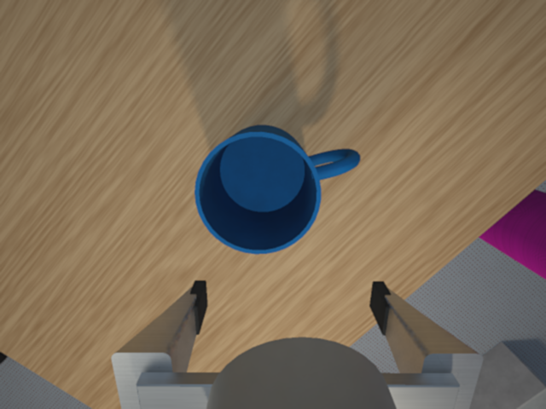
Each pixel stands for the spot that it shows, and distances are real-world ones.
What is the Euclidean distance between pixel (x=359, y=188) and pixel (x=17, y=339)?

Somewhere around 40.2 cm.

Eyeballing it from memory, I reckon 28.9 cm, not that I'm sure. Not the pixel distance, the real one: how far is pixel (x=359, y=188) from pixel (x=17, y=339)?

About 40.2 cm apart.

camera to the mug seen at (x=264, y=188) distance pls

The mug seen at (x=264, y=188) sits about 30.4 cm away.

